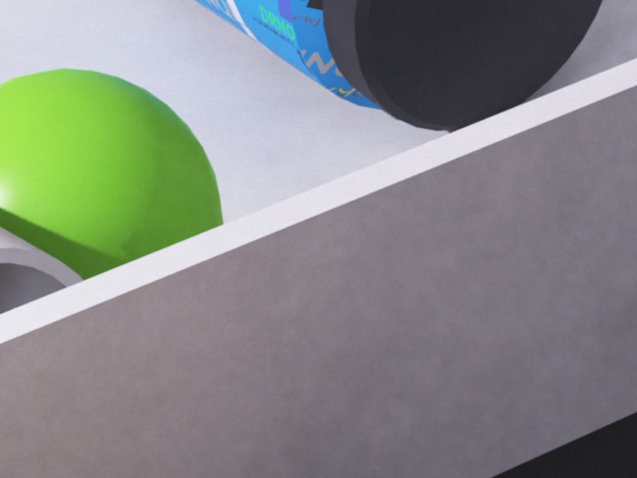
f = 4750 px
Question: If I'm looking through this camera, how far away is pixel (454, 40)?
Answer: 990 millimetres.

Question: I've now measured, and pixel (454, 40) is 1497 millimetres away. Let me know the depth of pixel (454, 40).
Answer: 1497 millimetres.

